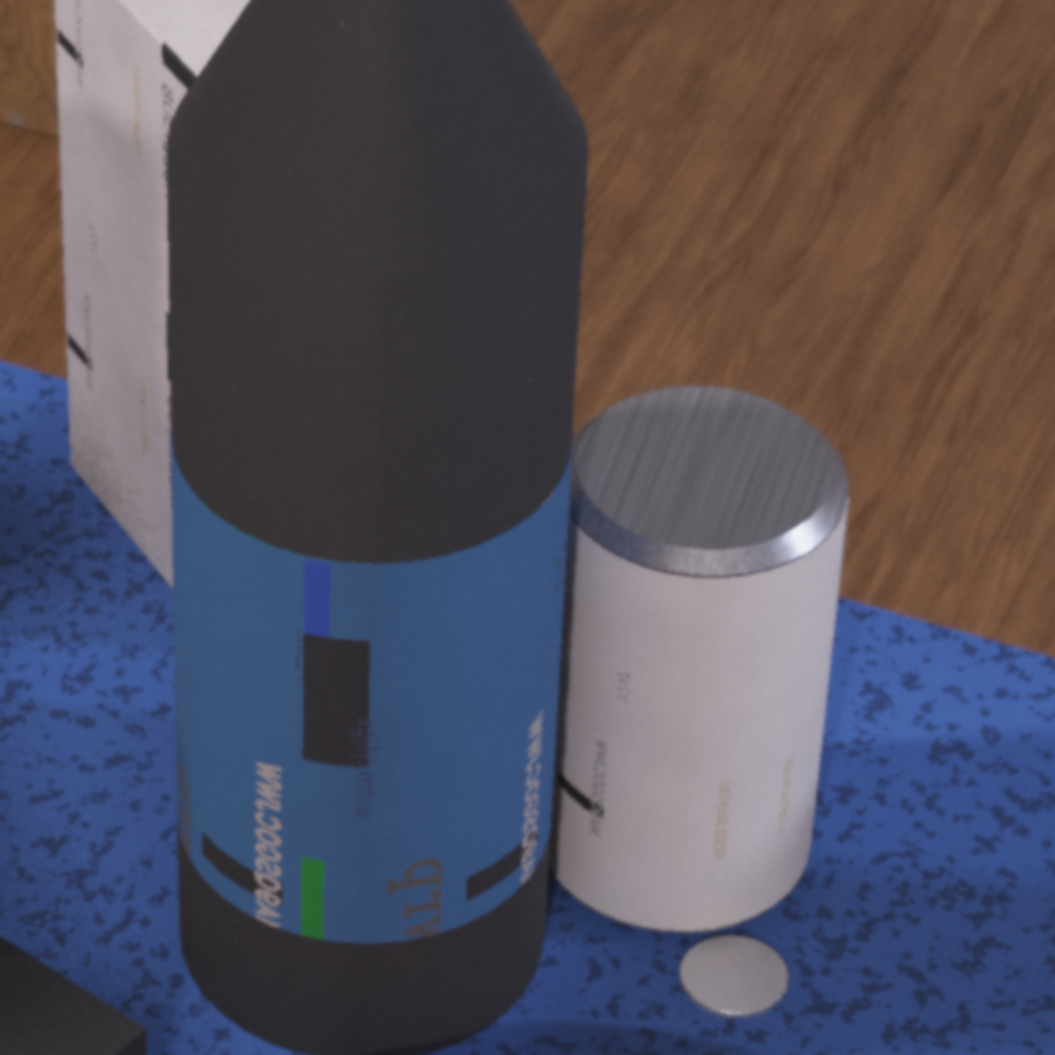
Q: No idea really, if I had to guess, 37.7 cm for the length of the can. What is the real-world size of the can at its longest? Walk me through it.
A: Depth ~ 112.6 cm
Endpoints: (683, 931), (715, 387)
Span in pixels = sqrt((715 - 683)**2 + (931 - 387)**2) = 545 px
Focal length ~ 4800 px
True span = depth * span in pixels / focal length = 112.6 * 545 / 4800 = 12.8 cm
